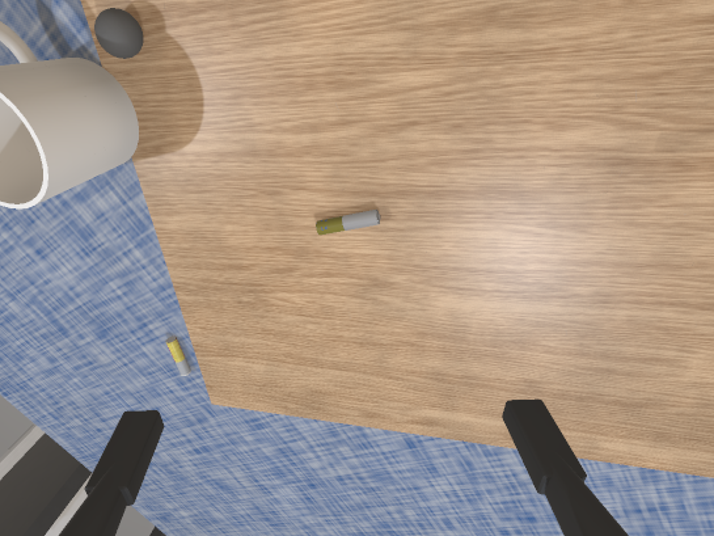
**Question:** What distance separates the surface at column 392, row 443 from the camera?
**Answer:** It's about 40.8 cm away.

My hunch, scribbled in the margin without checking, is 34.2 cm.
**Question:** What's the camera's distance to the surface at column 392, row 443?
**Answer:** 40.8 cm or so.

